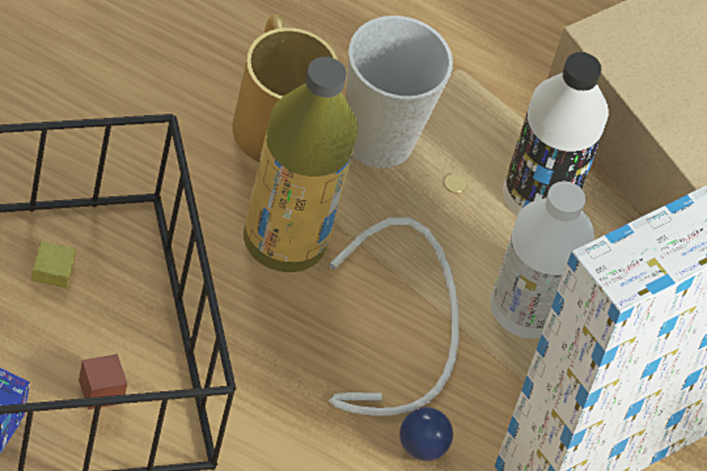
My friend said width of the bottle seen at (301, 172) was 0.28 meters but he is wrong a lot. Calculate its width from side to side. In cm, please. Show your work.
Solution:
Depth ≈ 299.2 cm
Opposite edges: (262, 153), (346, 174)
Span in the image = sqrt((346 - 262)^2 + (174 - 153)^2) = 87 px
Focal length ≈ 3780 px
Physical span = depth * span in the image / focal length = 299.2 * 87 / 3780 = 6.9 cm
